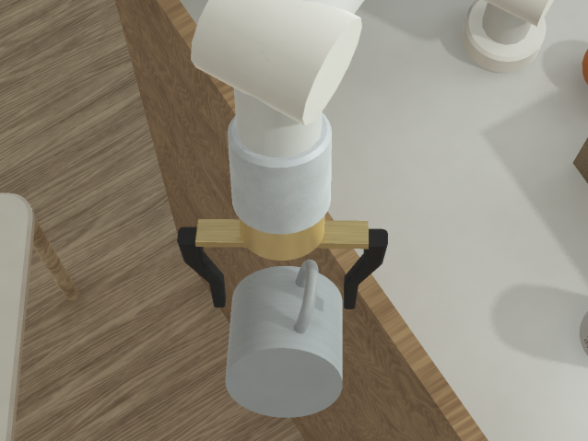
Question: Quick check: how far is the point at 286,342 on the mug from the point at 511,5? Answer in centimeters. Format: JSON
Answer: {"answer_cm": 56.5}

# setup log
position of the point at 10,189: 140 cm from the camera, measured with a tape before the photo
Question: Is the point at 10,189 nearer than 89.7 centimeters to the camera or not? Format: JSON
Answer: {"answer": false}

